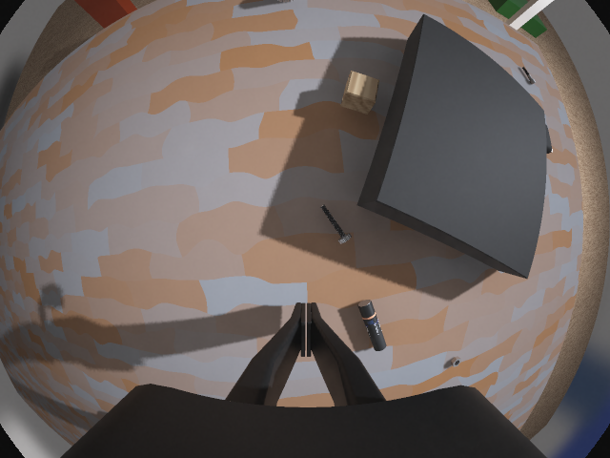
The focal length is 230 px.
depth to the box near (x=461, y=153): 11 cm
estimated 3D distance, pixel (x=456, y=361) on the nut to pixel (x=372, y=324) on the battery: 12 cm
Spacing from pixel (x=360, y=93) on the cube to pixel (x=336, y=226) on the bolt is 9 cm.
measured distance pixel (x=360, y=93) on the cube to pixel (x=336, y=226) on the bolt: 9 cm
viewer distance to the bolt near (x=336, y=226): 14 cm
